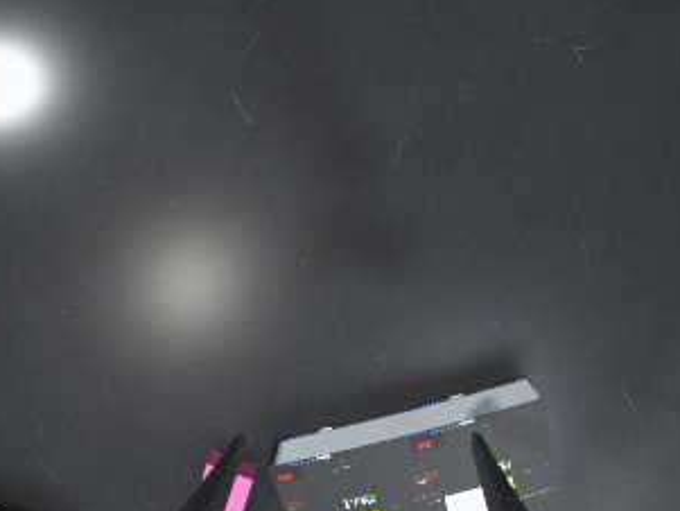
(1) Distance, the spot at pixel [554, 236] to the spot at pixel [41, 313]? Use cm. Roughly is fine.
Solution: The vector from the spot at pixel [554, 236] to the spot at pixel [41, 313] has a length of 28 centimeters.
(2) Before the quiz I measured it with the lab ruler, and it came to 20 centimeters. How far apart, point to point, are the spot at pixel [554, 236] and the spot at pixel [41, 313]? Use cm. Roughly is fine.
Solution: The direct distance between the spot at pixel [554, 236] and the spot at pixel [41, 313] works out to 20 centimeters.
